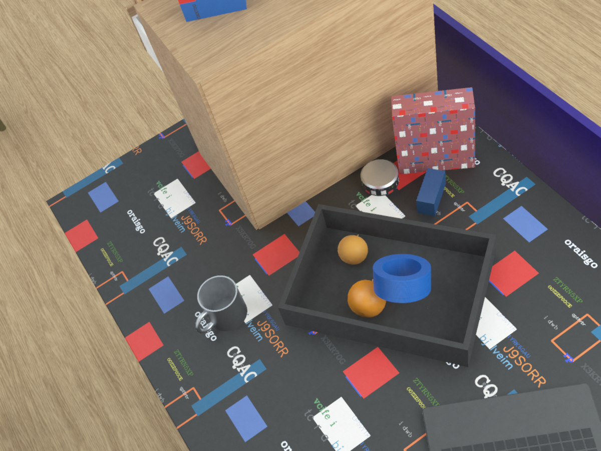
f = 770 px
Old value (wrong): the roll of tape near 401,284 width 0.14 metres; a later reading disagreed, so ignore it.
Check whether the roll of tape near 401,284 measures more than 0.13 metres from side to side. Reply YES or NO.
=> NO
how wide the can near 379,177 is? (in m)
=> roughly 0.08 metres
